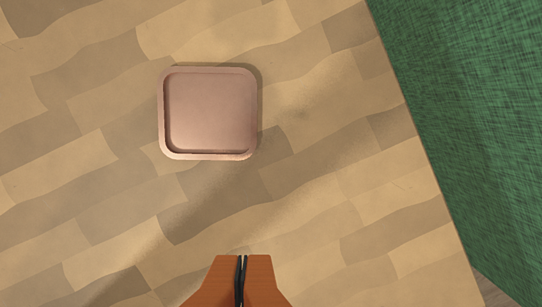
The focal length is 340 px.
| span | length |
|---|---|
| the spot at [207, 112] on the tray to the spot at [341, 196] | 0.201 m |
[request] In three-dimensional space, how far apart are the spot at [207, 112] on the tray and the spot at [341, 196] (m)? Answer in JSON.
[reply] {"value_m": 0.201}
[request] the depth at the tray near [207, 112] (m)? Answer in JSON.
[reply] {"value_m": 0.413}
